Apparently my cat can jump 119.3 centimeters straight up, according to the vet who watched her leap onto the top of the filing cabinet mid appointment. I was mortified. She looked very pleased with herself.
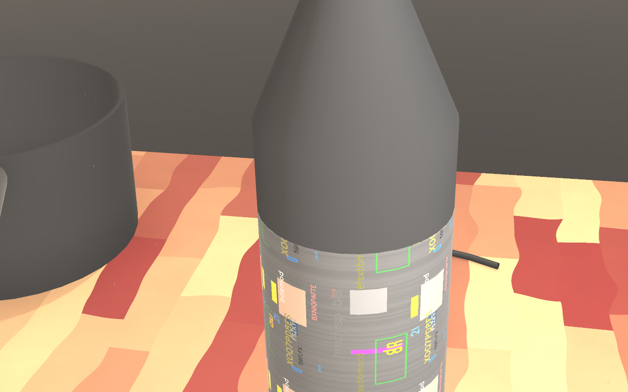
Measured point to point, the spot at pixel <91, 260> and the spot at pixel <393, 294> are 30.1 centimeters apart.
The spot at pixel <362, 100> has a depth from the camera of 30.9 centimeters.
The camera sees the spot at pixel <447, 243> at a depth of 35.1 centimeters.
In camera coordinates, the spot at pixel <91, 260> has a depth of 58.9 centimeters.
